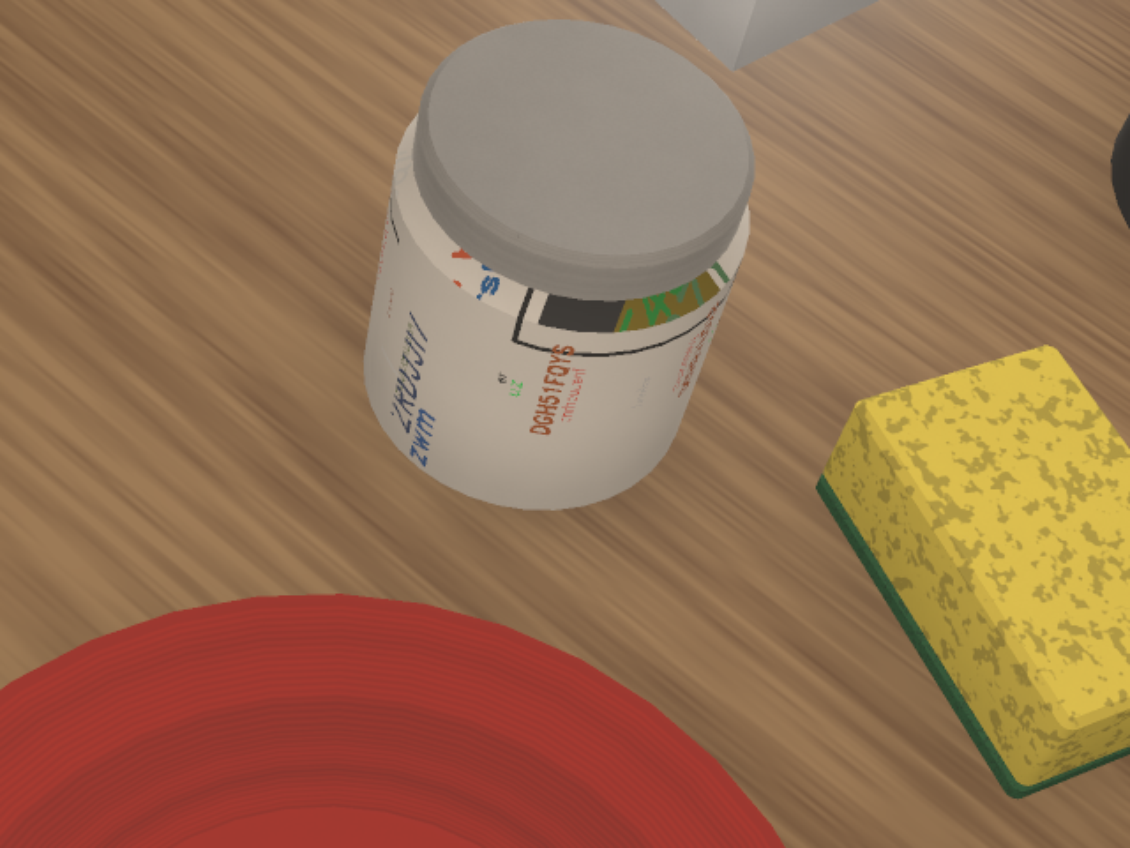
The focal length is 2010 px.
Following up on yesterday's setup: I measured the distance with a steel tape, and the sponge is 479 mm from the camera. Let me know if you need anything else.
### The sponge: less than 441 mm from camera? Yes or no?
no

